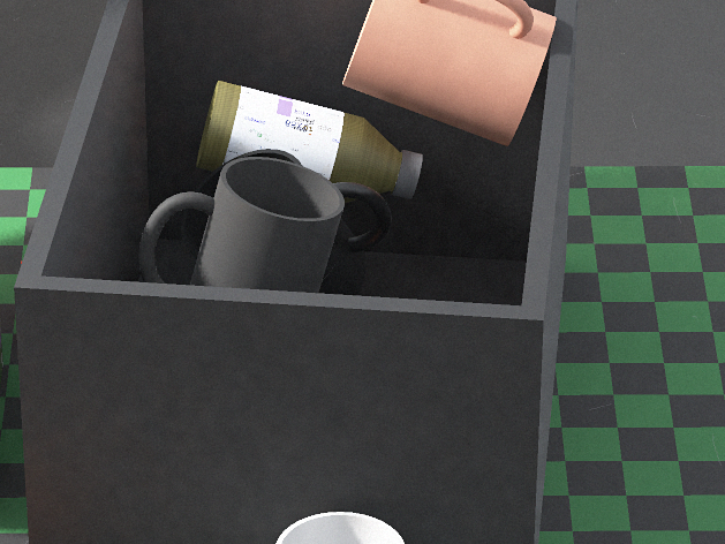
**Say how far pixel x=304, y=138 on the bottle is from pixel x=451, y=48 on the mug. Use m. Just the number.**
0.11

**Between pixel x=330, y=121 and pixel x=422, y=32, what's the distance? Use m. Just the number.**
0.09

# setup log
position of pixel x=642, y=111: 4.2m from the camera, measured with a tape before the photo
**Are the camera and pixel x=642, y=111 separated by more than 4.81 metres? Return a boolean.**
false

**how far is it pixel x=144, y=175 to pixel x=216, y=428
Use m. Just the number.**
0.38

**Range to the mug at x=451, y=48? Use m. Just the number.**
2.13

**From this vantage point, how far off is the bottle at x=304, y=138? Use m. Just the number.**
2.16

